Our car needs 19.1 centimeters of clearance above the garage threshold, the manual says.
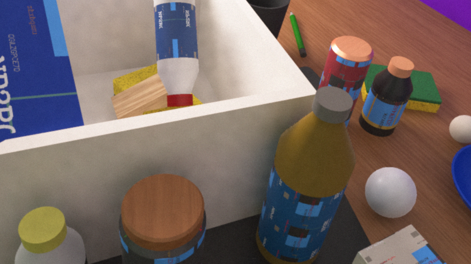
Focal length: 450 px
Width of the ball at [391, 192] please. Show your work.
Depth ~ 49.6 cm
Endpoints: (365, 192), (416, 192)
Span in pixels = 416 - 365 = 51 px
Actual span = depth * span in pixels / focal length = 49.6 * 51 / 450 = 5.6 cm
